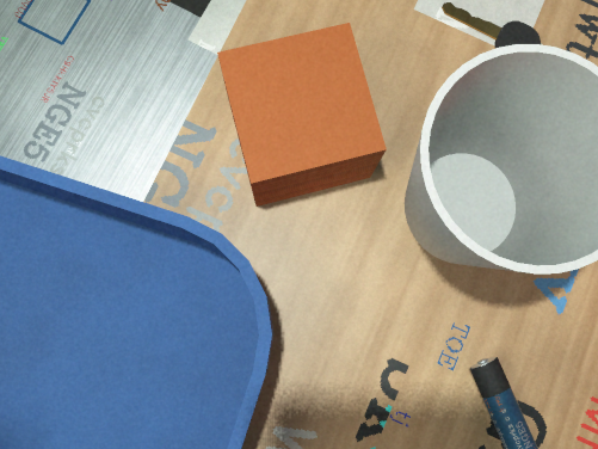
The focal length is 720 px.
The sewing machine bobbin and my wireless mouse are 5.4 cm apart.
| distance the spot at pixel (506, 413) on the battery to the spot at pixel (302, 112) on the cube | 16.6 cm |
